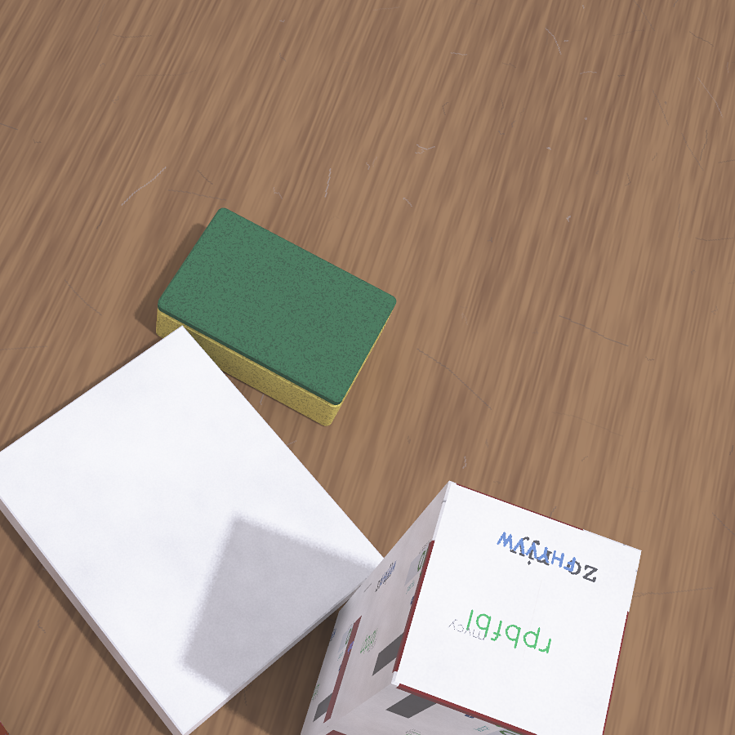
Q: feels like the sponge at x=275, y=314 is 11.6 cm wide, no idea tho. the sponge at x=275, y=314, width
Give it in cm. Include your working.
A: Distance from the camera ≈ 58.2 cm
Edge pixels: (236, 377), (306, 250)
Span in the image = √((306 − 236)² + (377 − 250)²) = 145 px
Focal length ≈ 1150 px
Real span = distance from the camera × span in the image ÷ focal length = 58.2 × 145 ÷ 1150 = 7.3 cm
